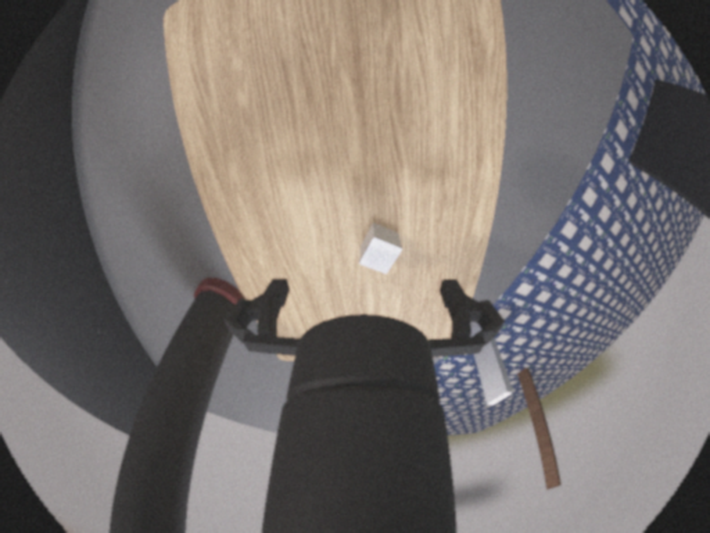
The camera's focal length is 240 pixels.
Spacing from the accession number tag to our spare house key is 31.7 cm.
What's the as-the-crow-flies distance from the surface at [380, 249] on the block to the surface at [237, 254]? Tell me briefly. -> About 18 cm.
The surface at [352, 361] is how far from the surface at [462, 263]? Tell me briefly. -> My estimate is 24.8 cm.
